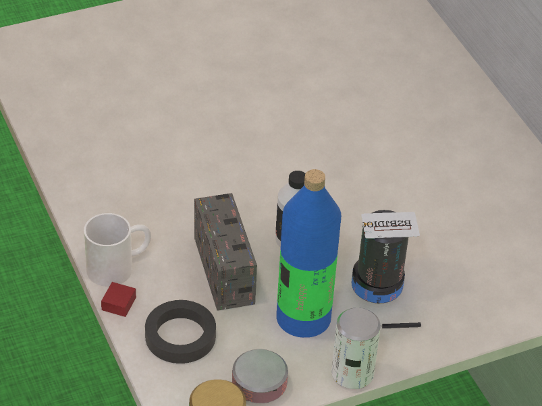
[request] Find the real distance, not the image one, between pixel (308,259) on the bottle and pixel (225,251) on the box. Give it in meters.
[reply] 0.18 meters
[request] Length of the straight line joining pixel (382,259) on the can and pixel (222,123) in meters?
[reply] 0.51 meters
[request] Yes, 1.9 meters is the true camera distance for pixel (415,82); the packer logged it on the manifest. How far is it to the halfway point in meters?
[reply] 0.95 meters
